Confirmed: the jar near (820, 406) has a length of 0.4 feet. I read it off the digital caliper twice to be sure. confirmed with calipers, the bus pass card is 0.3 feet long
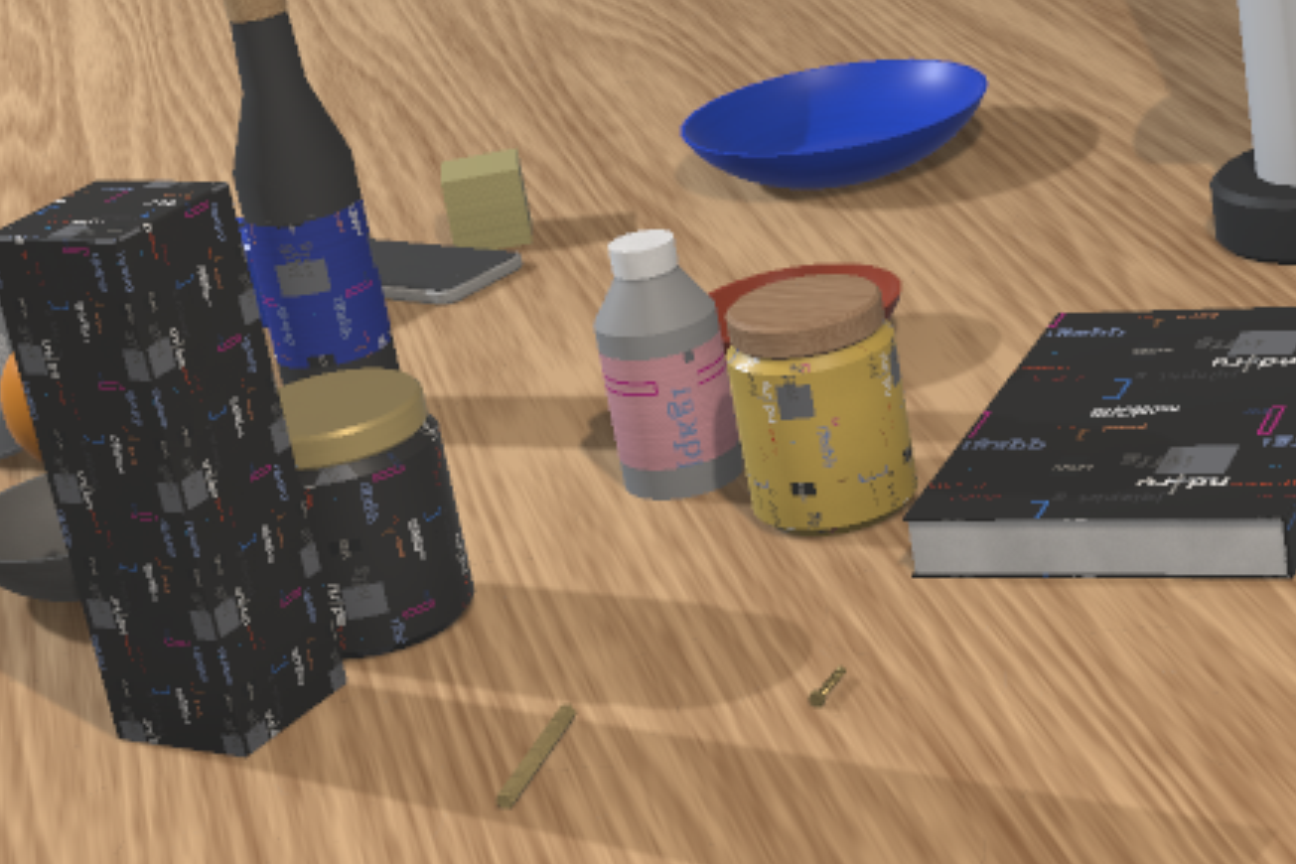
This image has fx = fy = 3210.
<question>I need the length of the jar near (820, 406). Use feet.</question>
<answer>0.4 feet</answer>
